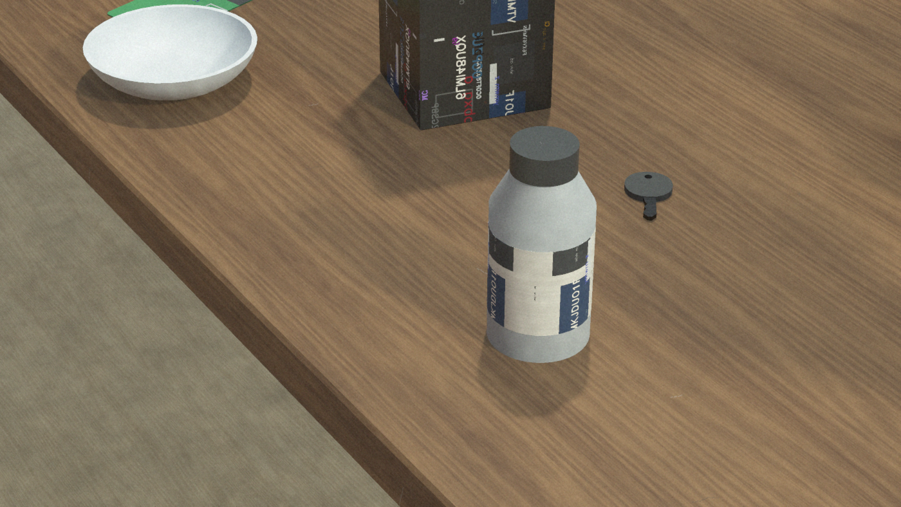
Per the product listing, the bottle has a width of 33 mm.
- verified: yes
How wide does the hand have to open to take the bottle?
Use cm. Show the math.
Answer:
Physical span ≈ 3.3 cm (given)
So the width is 3.3 cm.
